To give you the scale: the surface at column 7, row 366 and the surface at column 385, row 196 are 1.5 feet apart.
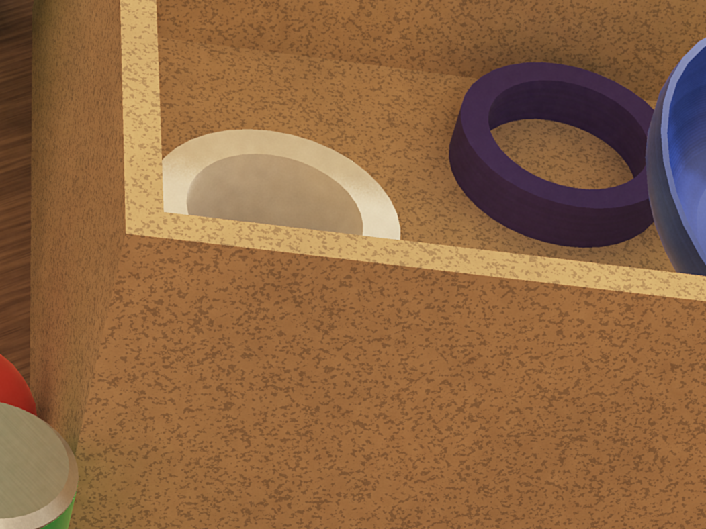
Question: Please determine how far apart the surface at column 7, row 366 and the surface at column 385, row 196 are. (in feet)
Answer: 1.5 feet.

